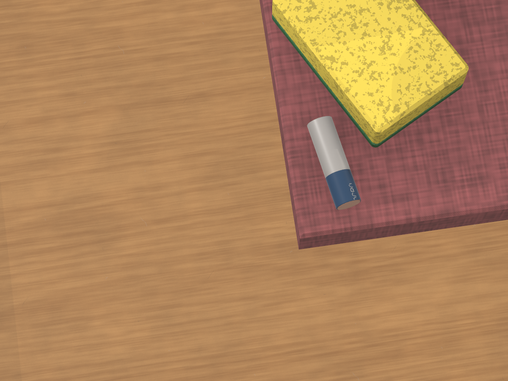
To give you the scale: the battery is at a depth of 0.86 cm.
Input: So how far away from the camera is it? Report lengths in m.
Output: It looks closer to 0.862 m, so I'd double-check that 0.86 cm.
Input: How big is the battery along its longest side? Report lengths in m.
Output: 0.052 m
